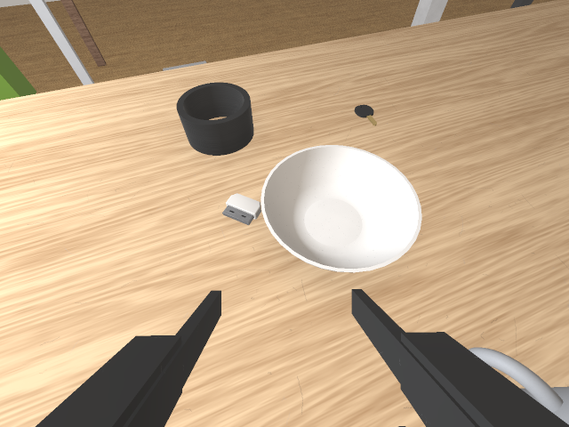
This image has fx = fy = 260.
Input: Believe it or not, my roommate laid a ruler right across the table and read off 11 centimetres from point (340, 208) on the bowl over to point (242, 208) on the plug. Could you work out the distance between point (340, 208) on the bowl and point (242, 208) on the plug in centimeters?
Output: 11 centimetres
